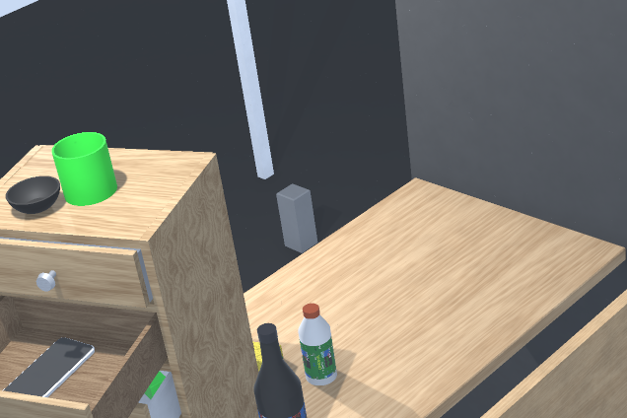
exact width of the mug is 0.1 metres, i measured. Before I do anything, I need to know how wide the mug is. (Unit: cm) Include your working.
Actual size ≈ 10.0 cm (as stated)
There's nothing to calculate: the width is 10.0 cm.
